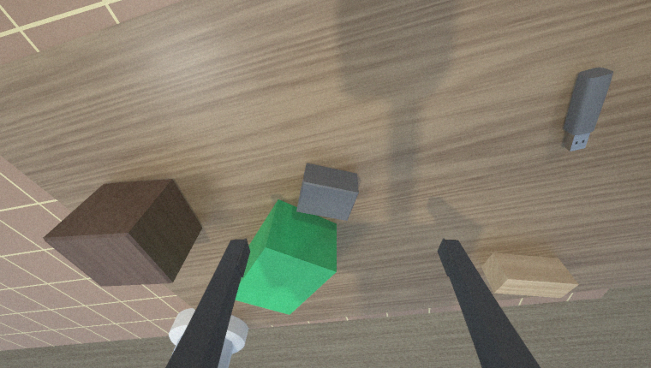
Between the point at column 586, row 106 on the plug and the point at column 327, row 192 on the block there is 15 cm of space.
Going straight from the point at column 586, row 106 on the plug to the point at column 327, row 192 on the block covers 15 cm.
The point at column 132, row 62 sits 14.1 cm from the camera.
